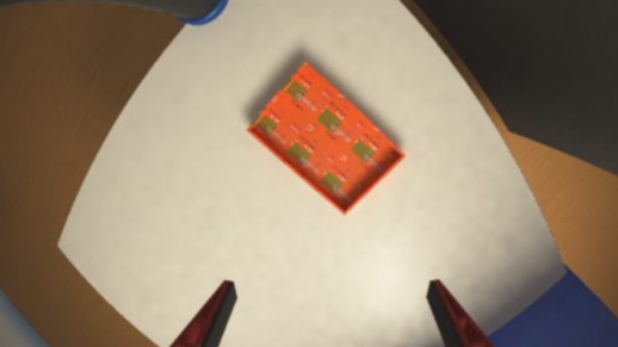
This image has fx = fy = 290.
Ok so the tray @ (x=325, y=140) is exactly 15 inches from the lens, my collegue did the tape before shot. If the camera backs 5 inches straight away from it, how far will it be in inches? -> That would be 20 inches.
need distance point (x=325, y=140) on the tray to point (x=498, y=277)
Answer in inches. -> It comes to 16 inches.
